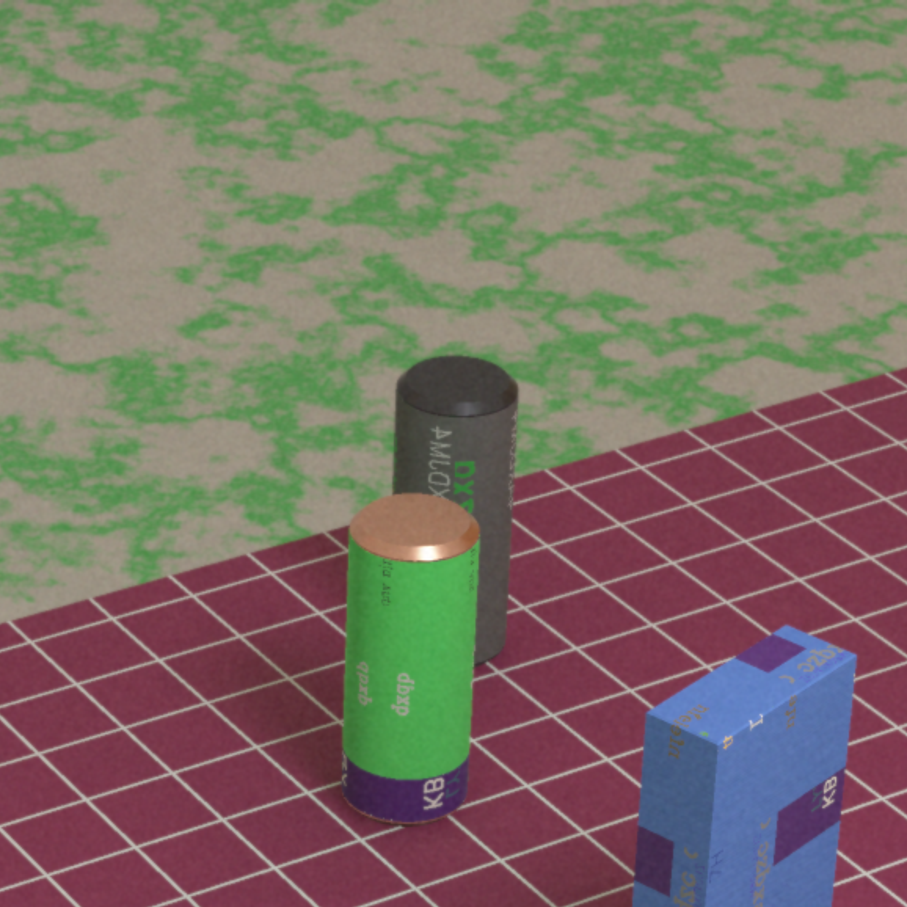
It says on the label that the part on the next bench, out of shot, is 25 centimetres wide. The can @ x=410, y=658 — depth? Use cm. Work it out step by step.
Real size: about 5.2 cm
Opposite edges: (345, 657), (472, 661)
Apparent size = sqrt((472 - 345)^2 + (661 - 657)^2) = 127 px
Focal length: about 4250 px
Depth = focal length * real size / apparent size = 4250 * 5.2 / 127 = 174.0 cm
